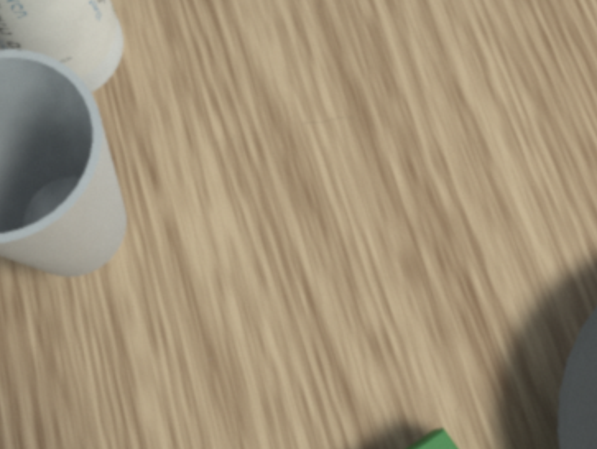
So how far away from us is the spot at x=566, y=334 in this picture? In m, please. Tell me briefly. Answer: 0.307 metres or so.
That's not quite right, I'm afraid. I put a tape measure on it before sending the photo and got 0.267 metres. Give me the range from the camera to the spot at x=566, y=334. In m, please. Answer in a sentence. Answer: The answer is 0.267 metres.
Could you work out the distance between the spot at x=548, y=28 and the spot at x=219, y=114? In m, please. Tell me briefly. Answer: 0.134 metres
